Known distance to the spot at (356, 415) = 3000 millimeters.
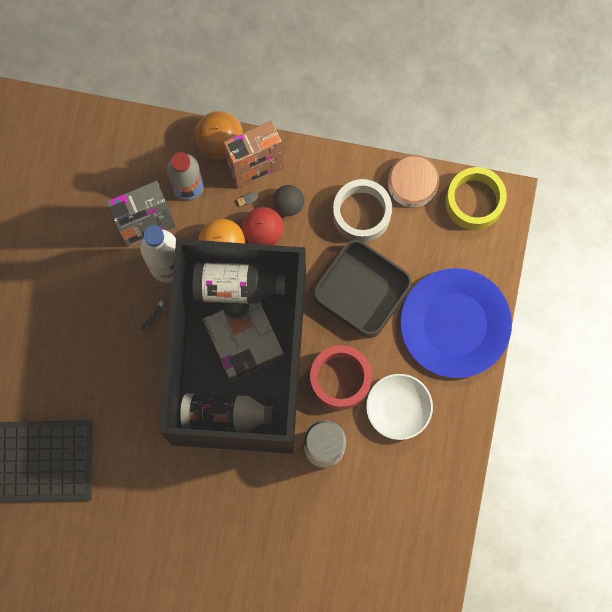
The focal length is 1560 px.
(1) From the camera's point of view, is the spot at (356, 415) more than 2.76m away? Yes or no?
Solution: Yes
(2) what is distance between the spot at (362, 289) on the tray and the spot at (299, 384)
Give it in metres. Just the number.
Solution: 0.22
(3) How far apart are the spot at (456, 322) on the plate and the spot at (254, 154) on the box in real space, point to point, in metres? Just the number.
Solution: 0.52
